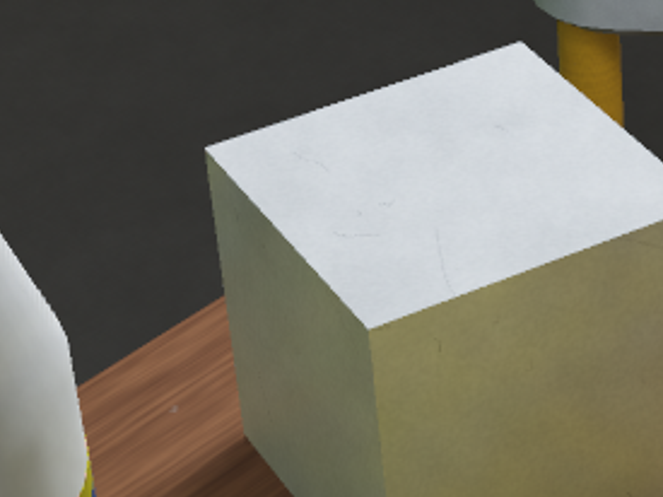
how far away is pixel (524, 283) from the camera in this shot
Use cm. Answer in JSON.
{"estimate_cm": 34.9}
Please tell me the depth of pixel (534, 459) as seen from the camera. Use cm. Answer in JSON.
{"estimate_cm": 36.5}
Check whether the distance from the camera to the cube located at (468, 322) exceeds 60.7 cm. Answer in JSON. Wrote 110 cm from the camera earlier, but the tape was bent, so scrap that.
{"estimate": false}
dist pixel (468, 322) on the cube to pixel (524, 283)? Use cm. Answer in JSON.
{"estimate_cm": 0.9}
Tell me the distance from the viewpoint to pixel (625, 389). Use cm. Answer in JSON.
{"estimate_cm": 36.7}
